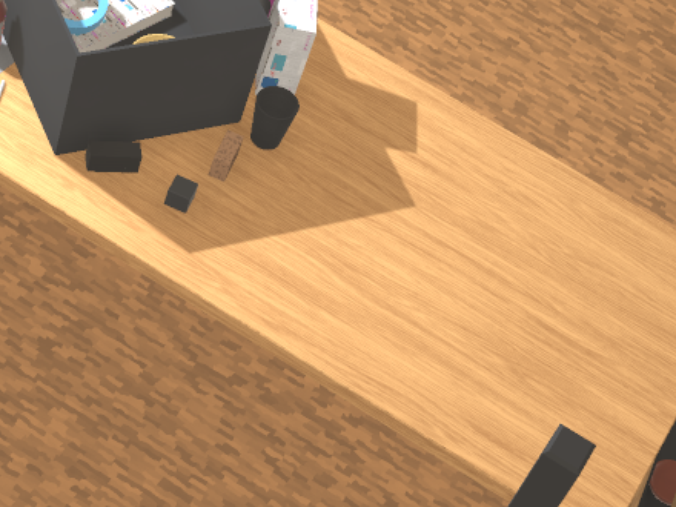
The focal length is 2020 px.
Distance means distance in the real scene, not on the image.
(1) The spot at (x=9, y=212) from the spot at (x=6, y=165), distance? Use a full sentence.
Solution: Taking depth into account, the spot at (x=9, y=212) and the spot at (x=6, y=165) are 1 metre apart.
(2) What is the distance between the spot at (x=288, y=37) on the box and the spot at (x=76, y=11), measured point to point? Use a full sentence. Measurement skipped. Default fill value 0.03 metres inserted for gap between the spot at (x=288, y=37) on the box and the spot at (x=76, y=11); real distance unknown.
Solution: In the real scene, the spot at (x=288, y=37) on the box and the spot at (x=76, y=11) are separated by 0.34 metres, point to point.
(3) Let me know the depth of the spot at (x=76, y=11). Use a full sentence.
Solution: The scene depth at the spot at (x=76, y=11) is 3.09 metres.
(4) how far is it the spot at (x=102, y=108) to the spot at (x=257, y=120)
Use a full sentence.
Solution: Between the spot at (x=102, y=108) and the spot at (x=257, y=120), the distance is 0.25 metres.
